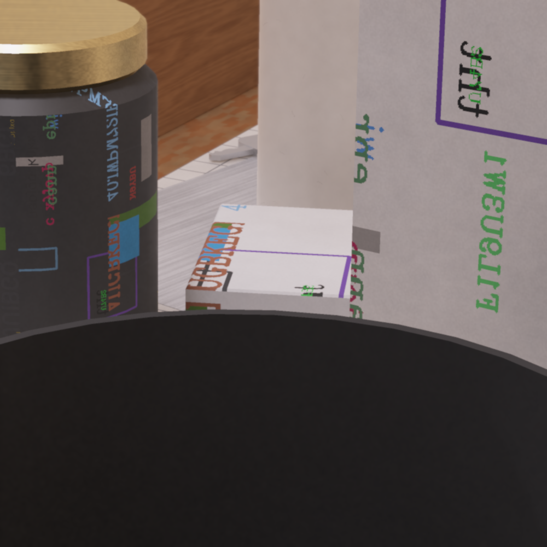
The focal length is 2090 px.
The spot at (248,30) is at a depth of 333 centimeters.
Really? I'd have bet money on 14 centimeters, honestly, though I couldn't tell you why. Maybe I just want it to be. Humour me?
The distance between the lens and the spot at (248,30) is 333 centimeters.
